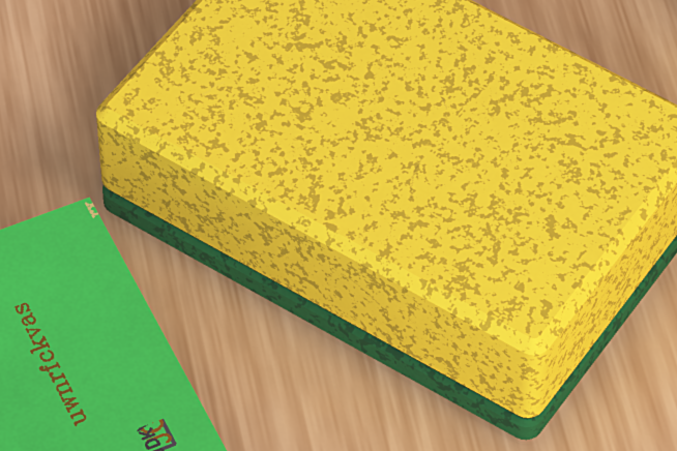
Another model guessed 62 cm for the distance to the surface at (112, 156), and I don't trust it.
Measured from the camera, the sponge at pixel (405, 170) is 57.8 cm away.
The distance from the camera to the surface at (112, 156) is 59.3 cm.
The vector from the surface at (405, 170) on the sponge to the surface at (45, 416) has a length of 7.7 cm.
